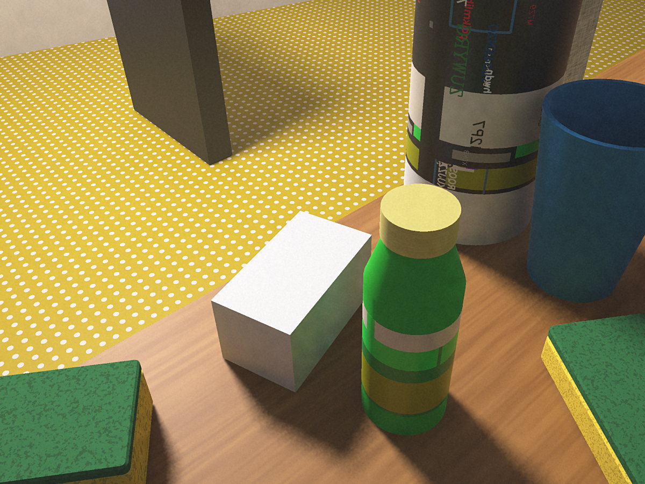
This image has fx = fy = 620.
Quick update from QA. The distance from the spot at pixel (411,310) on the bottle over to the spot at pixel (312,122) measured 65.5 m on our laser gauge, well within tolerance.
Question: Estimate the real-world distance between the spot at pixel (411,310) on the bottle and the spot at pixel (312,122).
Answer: Roughly 65.5 inches. The 65.5 m figure must have the wrong number or unit.

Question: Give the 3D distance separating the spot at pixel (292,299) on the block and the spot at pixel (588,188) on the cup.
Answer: ~6 inches

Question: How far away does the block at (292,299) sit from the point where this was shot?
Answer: ~11.9 inches

